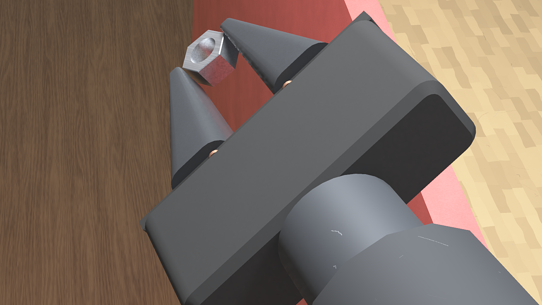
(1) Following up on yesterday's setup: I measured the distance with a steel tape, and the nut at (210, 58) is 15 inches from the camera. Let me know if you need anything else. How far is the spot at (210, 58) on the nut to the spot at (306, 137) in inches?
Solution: 3.6 inches
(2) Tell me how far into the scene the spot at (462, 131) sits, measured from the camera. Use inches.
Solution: 11.7 inches
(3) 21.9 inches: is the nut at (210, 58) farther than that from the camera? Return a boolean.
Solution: false
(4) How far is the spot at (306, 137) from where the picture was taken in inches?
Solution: 11.9 inches
